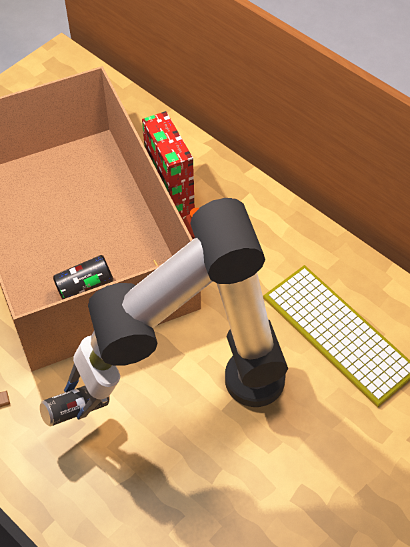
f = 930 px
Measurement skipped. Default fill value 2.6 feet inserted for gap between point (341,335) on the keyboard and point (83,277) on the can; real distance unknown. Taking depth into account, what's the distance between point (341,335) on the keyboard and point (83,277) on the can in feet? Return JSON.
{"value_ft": 1.9}
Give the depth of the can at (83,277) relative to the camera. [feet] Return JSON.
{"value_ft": 6.7}
